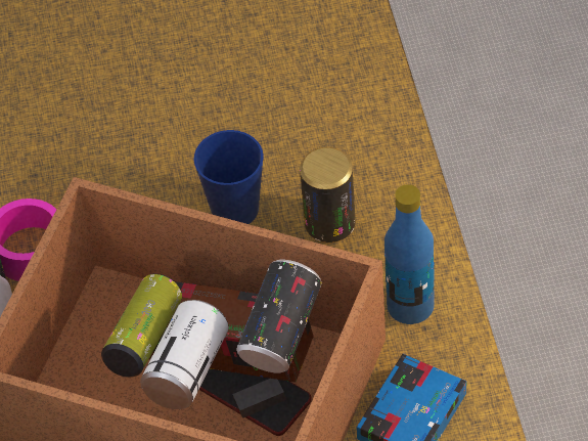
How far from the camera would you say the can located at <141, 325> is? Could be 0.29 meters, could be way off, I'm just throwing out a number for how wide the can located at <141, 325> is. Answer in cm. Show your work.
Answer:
Real size ≈ 5.1 cm
Opposite edges: (123, 314), (160, 336)
Size in the image = √((160 - 123)² + (336 - 314)²) = 43 px
Focal length ≈ 2440 px
Distance = focal length × real size / size in the image = 2440 × 5.1 / 43 = 289.4 cm
